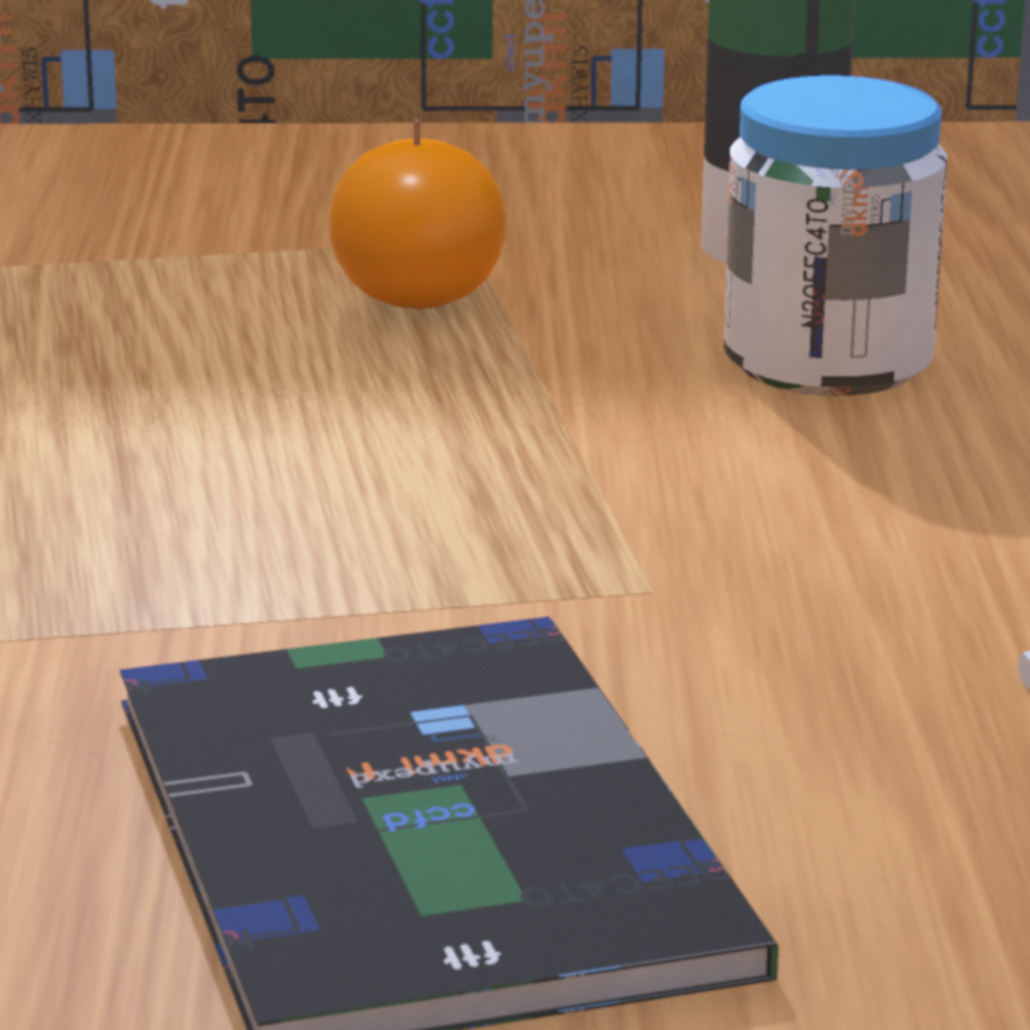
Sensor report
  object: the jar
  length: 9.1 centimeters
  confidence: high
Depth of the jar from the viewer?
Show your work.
Physical span ≈ 9.1 cm (as stated)
Edge pixels: (829, 395), (841, 77)
Span in the image = sqrt((841 - 829)^2 + (395 - 77)^2) = 318 px
Focal length ≈ 3080 px
Distance from the camera = focal length * physical span / span in the image = 3080 * 9.1 / 318 = 88.1 cm
